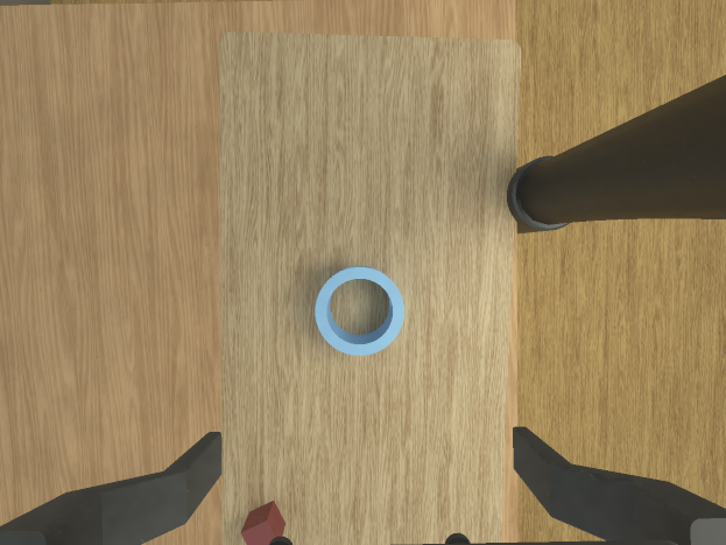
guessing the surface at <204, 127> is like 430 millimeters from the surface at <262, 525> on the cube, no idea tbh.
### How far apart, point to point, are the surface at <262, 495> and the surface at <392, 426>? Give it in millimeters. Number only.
192

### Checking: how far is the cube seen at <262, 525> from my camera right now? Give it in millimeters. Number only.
442

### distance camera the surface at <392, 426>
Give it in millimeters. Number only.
473

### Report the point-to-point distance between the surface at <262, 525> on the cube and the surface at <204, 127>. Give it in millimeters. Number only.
490

